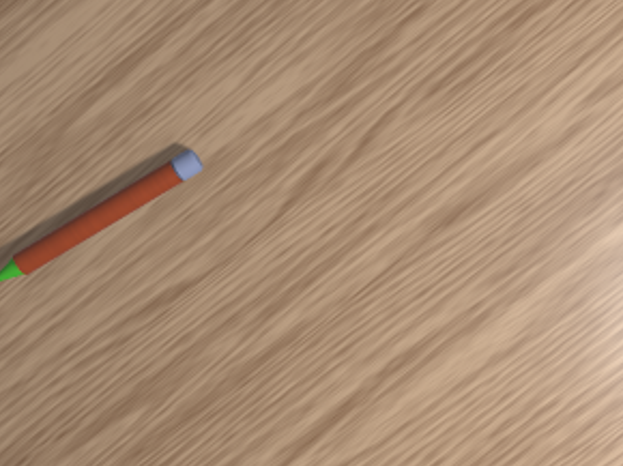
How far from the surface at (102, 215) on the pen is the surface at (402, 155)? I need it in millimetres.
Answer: 108 mm
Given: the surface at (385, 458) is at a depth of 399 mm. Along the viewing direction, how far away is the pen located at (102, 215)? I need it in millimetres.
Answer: 382 mm
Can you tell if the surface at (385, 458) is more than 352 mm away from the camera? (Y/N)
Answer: Y
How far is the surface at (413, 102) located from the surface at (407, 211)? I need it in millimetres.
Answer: 39 mm
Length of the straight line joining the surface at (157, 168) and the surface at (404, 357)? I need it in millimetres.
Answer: 112 mm
